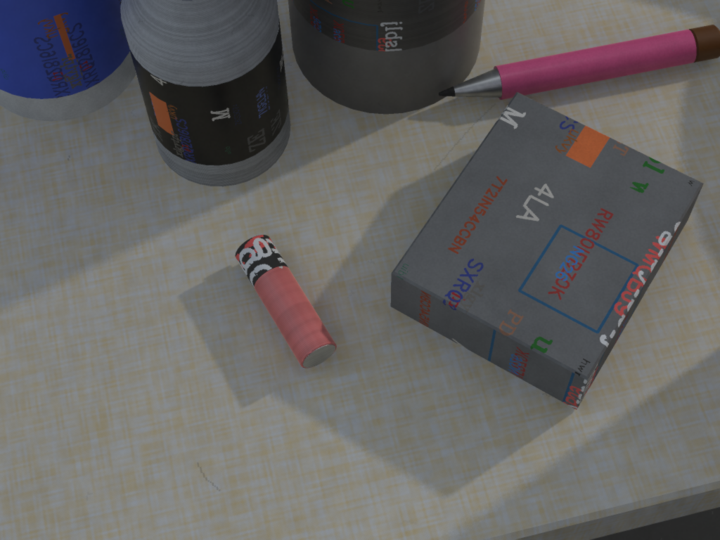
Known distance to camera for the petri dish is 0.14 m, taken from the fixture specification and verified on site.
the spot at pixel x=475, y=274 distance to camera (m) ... 0.436
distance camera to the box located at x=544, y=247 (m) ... 0.44
